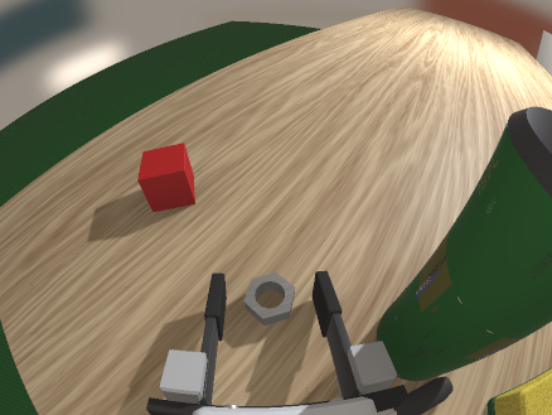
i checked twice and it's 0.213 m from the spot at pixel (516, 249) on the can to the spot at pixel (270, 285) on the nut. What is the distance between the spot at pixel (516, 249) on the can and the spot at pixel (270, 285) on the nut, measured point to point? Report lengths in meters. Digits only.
0.213
